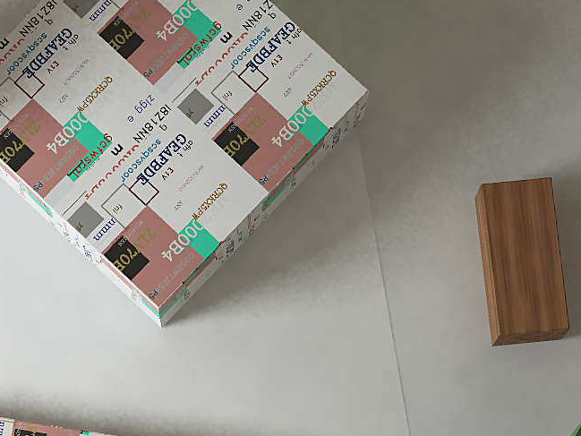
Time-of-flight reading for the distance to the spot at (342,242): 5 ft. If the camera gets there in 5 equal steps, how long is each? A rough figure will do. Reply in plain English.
Going by the figure you gave, it's 1 ft.
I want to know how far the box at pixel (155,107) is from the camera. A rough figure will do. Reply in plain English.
5 ft.
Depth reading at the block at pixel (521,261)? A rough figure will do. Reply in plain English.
5 ft.
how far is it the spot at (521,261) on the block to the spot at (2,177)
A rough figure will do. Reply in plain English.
I get 1 ft.
